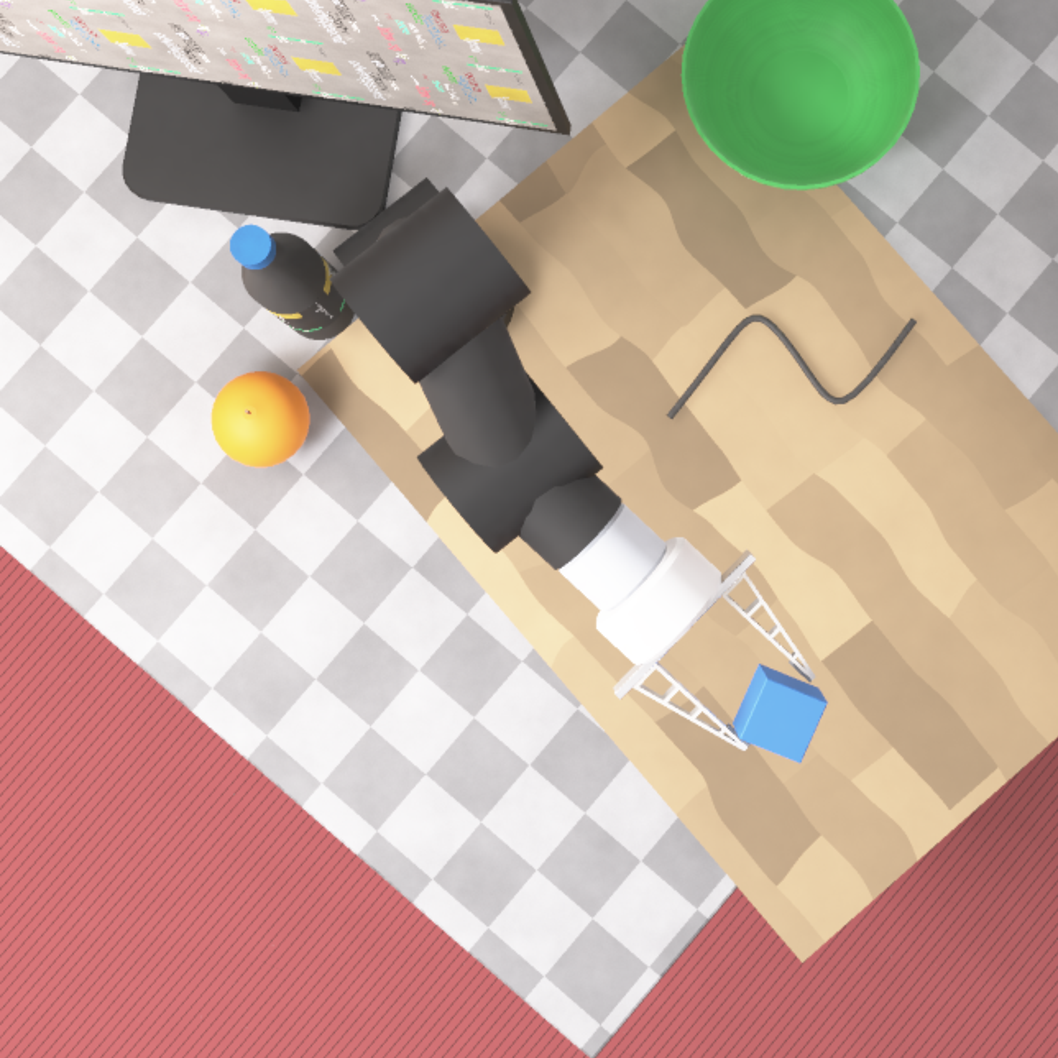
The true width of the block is 0.05 m.
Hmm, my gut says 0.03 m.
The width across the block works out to 0.05 m.
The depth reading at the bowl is 1.95 m.
